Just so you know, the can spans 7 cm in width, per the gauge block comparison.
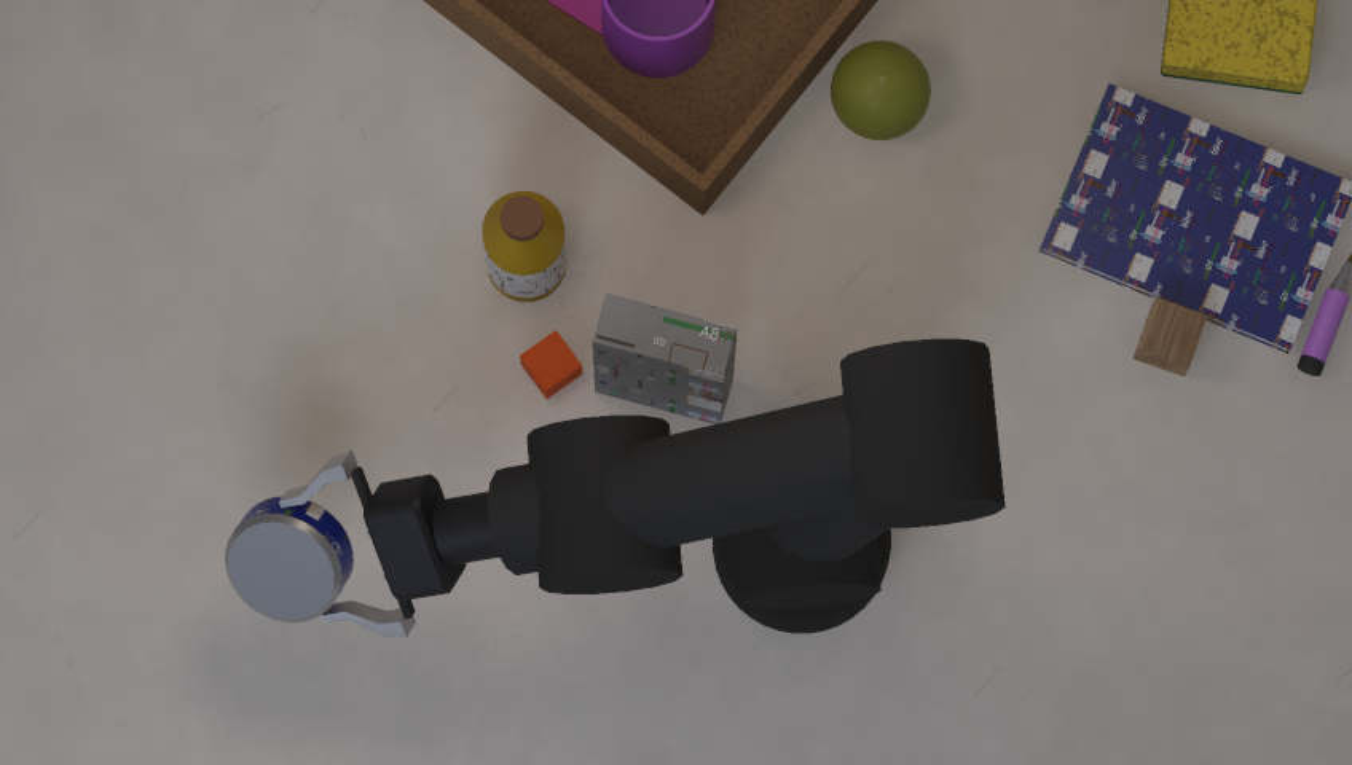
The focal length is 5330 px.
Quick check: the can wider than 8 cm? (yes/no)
no
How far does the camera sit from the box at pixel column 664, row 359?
roughly 309 cm
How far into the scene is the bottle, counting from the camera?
roughly 314 cm
